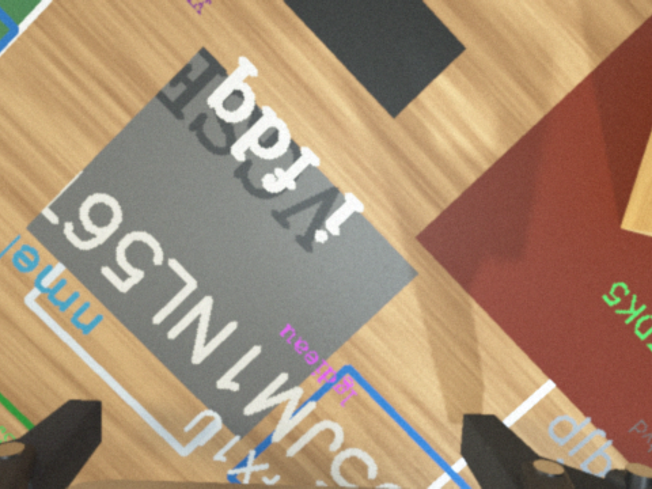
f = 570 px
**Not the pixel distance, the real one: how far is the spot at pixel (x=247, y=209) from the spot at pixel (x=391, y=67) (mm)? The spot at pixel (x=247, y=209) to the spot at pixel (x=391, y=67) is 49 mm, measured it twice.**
49

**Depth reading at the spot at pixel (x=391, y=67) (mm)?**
138

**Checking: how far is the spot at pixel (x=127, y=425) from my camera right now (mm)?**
147

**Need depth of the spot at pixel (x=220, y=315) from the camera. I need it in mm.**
144

